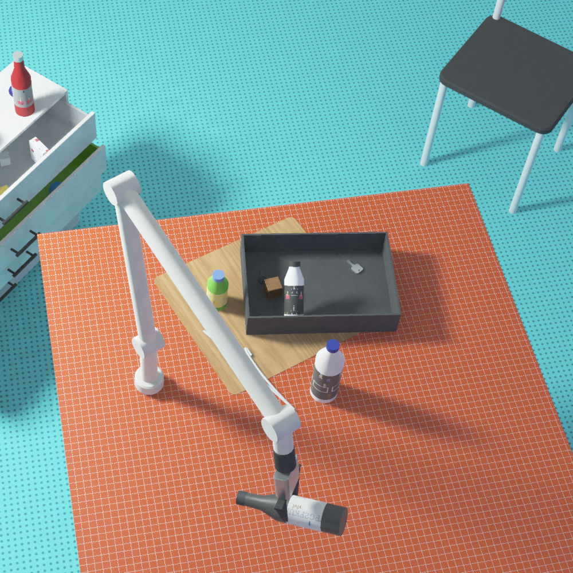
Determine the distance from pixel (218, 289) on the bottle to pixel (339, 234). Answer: 0.37 m
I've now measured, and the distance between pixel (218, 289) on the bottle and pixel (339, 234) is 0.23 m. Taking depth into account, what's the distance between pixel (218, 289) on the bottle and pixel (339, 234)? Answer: 0.23 m
